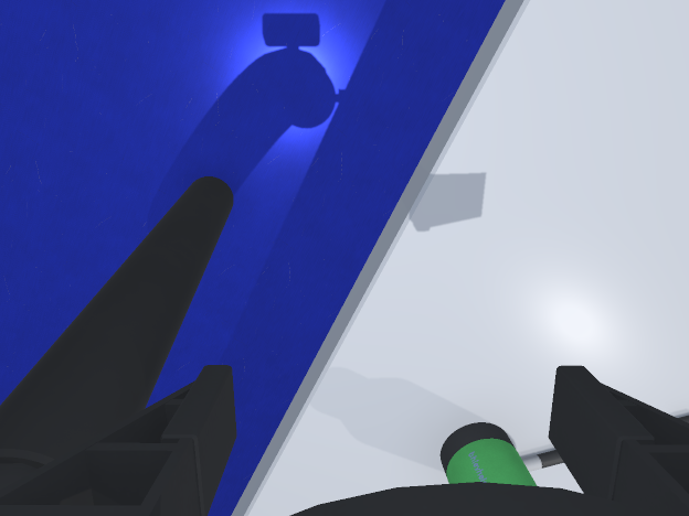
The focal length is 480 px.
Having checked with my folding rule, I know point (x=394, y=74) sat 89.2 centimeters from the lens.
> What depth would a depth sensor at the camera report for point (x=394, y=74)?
That's given as 89.2 centimeters.
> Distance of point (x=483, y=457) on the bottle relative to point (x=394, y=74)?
75.8 centimeters
